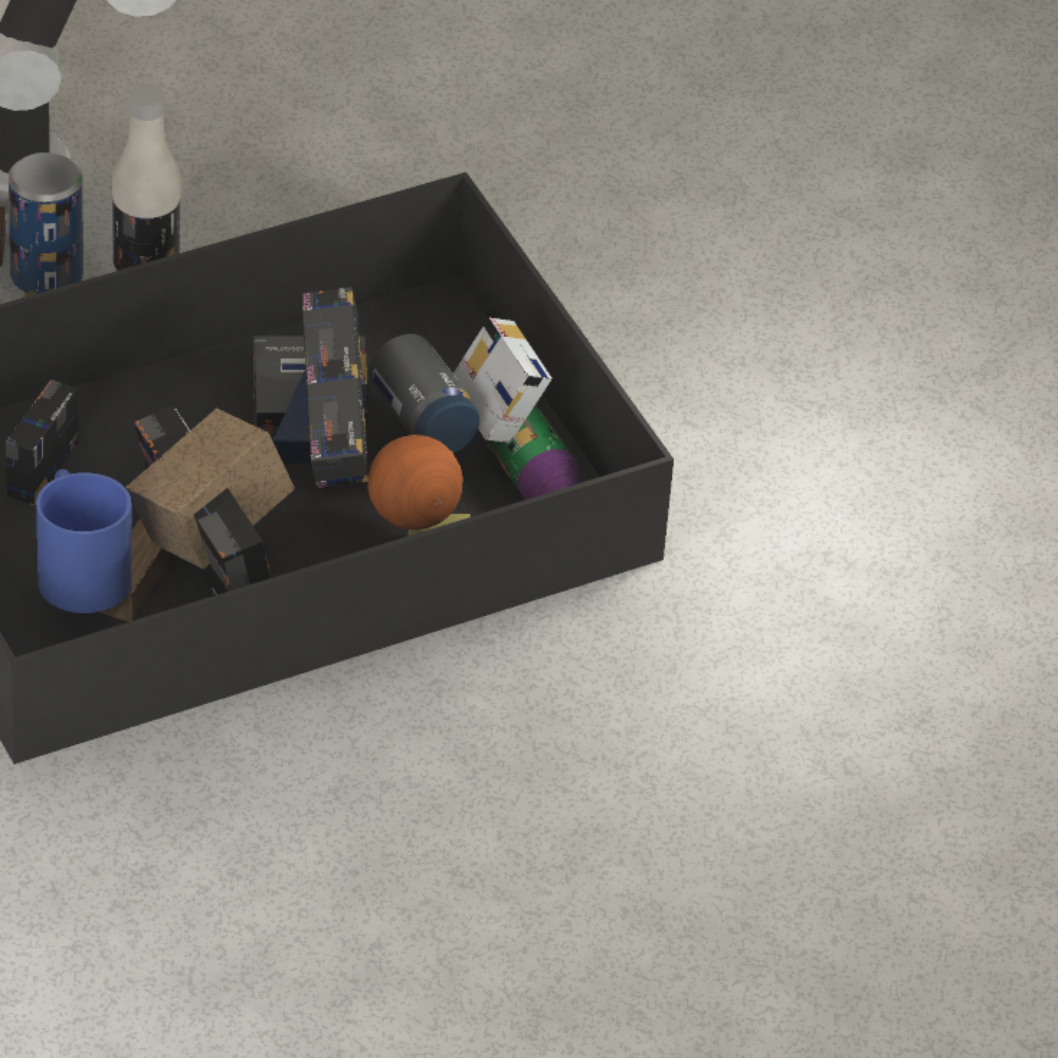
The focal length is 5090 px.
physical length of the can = 0.12 m
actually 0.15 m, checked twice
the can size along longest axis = 0.15 m
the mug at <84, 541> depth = 5.03 m
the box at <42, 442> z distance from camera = 5.23 m
